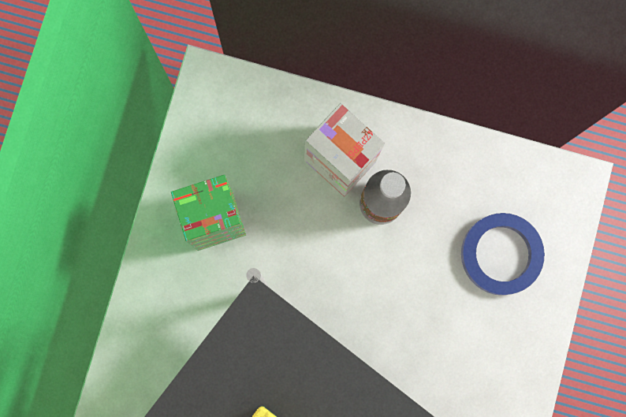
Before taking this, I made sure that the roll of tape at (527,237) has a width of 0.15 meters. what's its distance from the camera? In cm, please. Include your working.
Actual size = 15.0 cm, as given
Opposite edges: (461, 254), (544, 254)
Size in pixels = 544 - 461 = 83 px
Focal length ≈ 1270 px
Distance from the camera = focal length · actual size / size in pixels = 1270 · 15.0 / 83 = 229.5 cm
